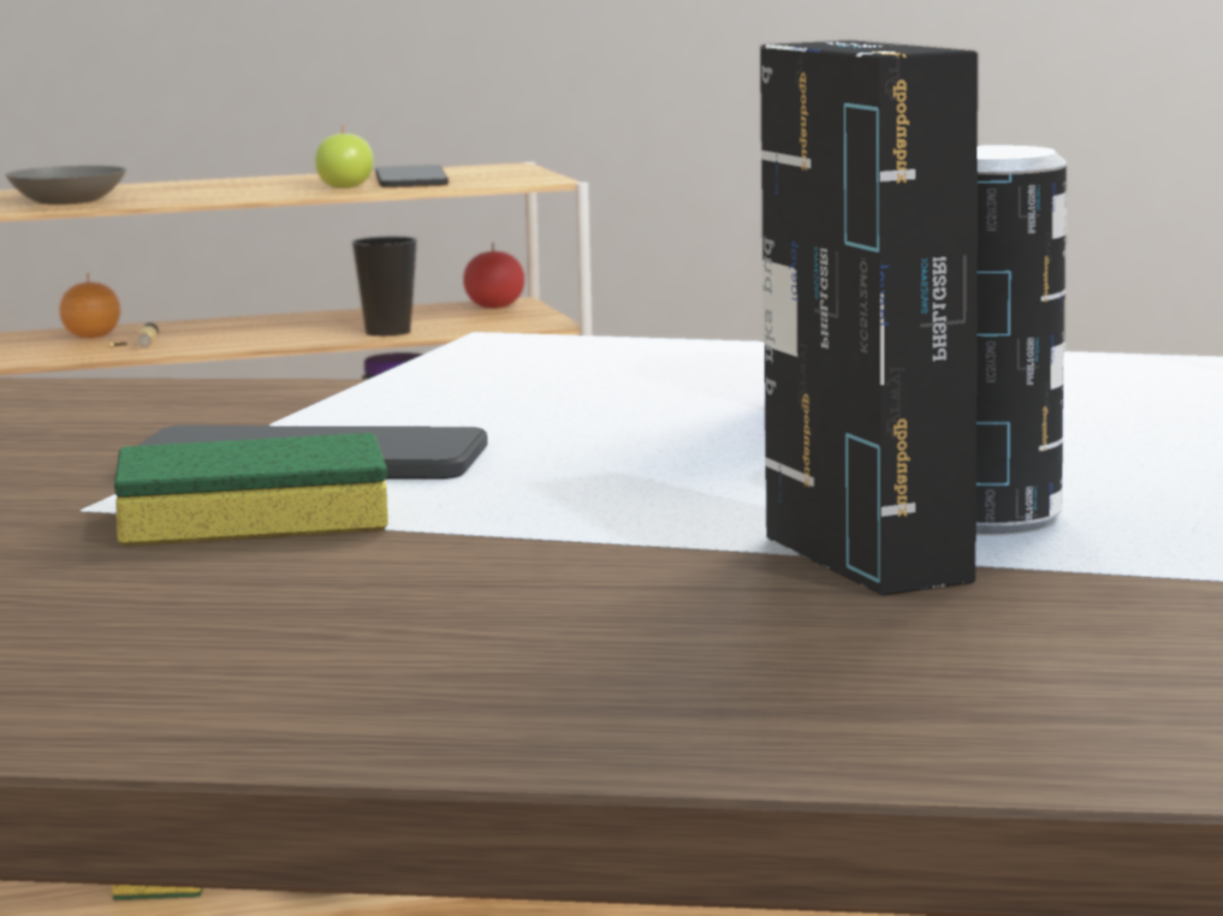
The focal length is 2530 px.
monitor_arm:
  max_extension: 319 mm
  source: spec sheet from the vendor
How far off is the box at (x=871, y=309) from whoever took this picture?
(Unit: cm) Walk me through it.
Physical span ≈ 17.8 cm
Endpoints: (868, 42), (868, 588)
Span in pixels = 588 − 42 = 546 px
Distance = focal length × physical span ÷ span in pixels = 2530 × 17.8 ÷ 546 = 82.5 cm
